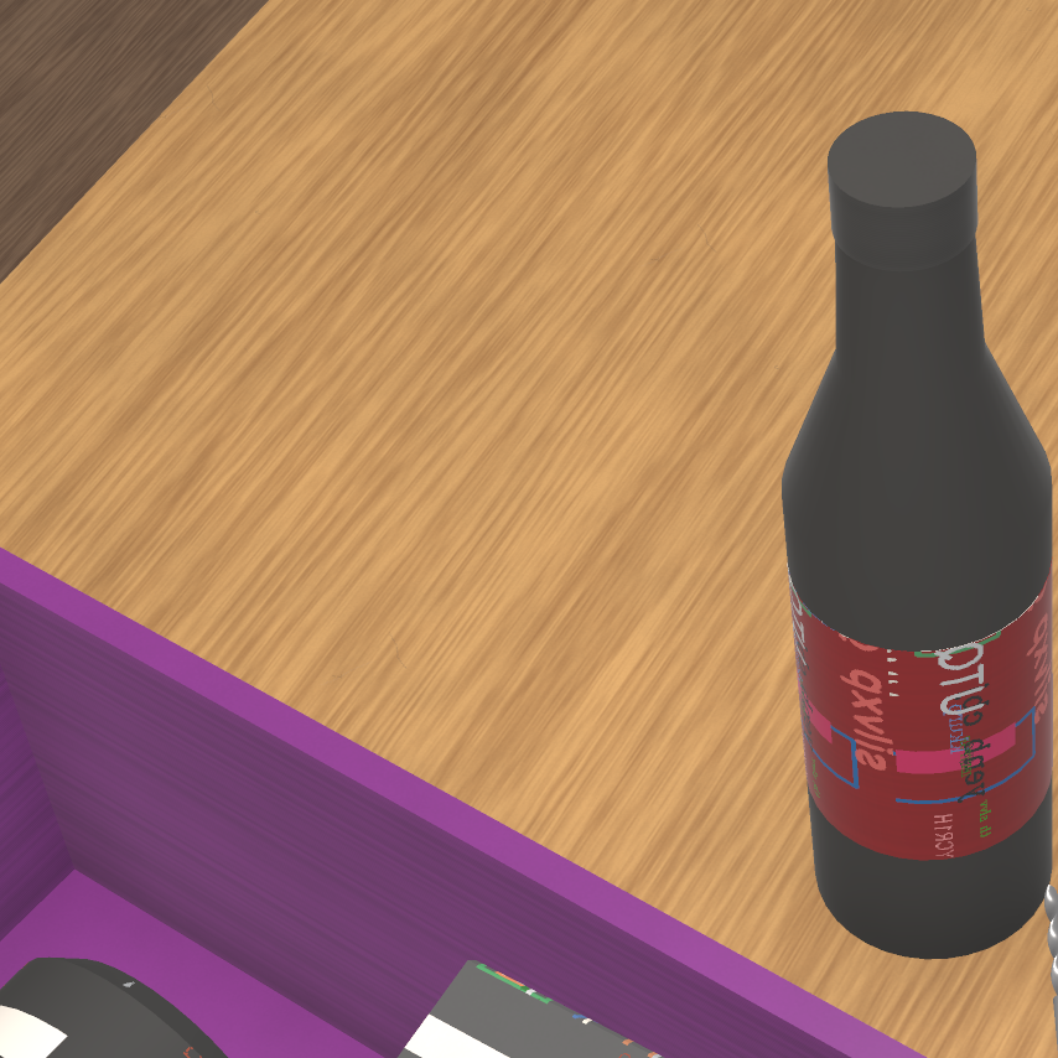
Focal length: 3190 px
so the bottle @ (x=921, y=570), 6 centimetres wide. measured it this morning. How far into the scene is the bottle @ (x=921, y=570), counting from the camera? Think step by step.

Real size ≈ 6.0 cm (given)
Edge pixels: (786, 537), (1051, 533)
Apparent size = √((1051 − 786)² + (537 − 533)²) = 265 px
Distance from the camera = focal length × real size ÷ apparent size = 3190 × 6.0 ÷ 265 = 72.2 cm
